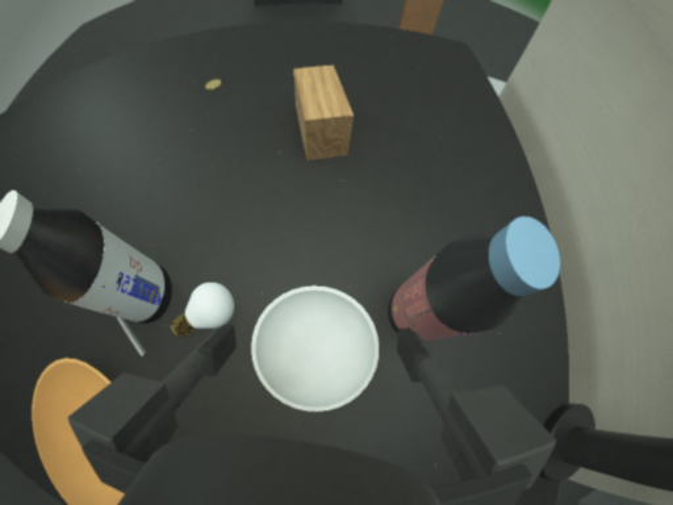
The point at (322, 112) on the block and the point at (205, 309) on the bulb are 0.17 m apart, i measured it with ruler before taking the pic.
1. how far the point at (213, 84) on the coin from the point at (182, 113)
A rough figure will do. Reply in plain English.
The segment joining the point at (213, 84) on the coin and the point at (182, 113) has a length of 0.06 m.
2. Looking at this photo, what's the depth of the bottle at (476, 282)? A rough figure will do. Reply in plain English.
The bottle at (476, 282) has a depth from the camera of 0.1 m.
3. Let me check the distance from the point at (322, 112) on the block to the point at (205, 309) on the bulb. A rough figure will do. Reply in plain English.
From the point at (322, 112) on the block to the point at (205, 309) on the bulb it is 0.17 m.
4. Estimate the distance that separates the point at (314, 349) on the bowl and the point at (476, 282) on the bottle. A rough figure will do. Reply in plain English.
Between the point at (314, 349) on the bowl and the point at (476, 282) on the bottle, the distance is 0.13 m.
